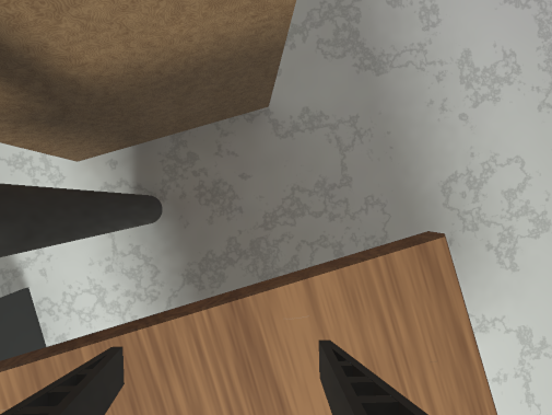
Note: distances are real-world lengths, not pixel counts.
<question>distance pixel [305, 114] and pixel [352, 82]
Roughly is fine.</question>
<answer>7 inches</answer>
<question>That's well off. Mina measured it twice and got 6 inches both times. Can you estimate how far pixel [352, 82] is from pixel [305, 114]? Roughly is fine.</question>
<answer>6 inches</answer>
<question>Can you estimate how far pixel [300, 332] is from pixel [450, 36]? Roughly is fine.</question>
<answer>40 inches</answer>
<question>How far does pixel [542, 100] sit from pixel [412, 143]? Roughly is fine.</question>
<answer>15 inches</answer>
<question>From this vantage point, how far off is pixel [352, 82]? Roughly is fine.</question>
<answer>37 inches</answer>
